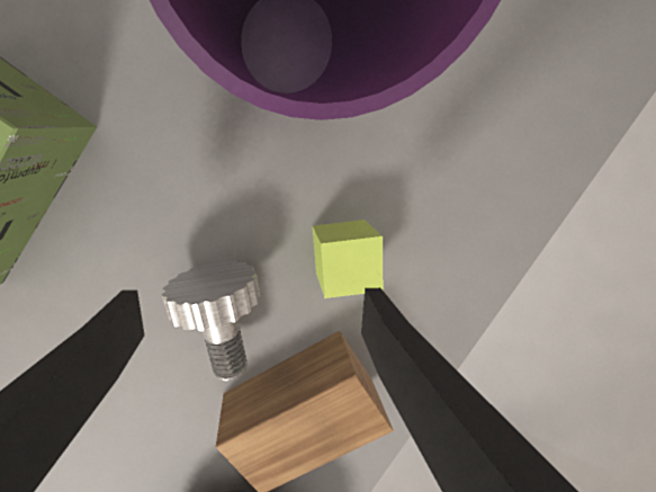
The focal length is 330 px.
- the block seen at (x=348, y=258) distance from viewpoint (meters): 0.17
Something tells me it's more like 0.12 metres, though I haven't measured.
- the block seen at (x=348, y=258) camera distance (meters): 0.17
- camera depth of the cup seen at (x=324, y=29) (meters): 0.15
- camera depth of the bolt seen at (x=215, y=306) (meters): 0.14
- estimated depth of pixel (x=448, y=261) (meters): 0.21
